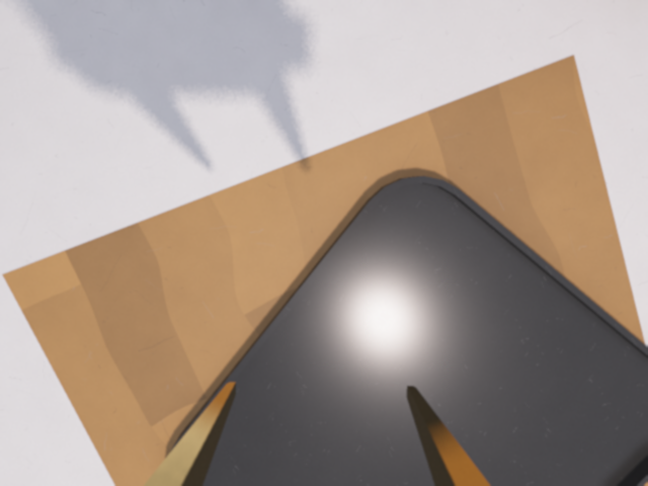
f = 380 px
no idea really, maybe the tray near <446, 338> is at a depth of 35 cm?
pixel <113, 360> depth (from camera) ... 27 cm
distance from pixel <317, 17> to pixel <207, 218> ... 15 cm
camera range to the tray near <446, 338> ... 27 cm
